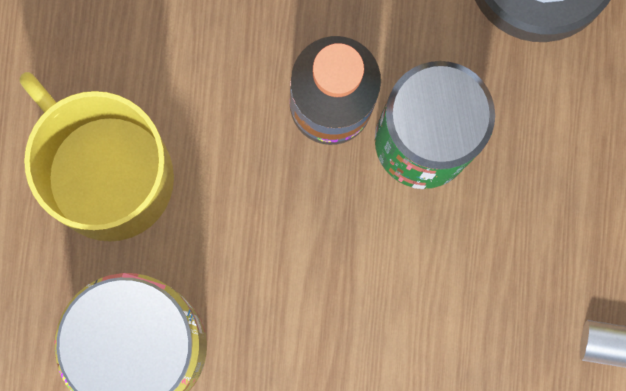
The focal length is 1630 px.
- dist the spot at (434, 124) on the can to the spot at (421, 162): 2.4 cm
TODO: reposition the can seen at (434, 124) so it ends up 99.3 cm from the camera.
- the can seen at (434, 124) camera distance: 98.3 cm
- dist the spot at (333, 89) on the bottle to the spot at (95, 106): 16.8 cm
